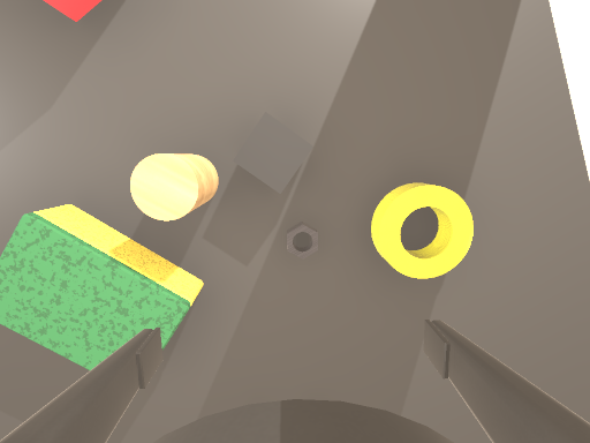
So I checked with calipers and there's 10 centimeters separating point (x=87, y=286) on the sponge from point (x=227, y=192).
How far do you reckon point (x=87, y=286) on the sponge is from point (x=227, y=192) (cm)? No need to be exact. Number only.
10

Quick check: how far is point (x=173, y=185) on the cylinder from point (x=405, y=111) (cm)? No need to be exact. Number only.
16

